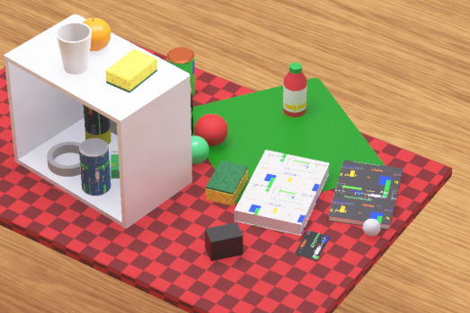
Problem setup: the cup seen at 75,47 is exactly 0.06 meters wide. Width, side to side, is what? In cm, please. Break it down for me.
Real span: about 6.0 cm (from the question)
So the width is 6.0 cm.
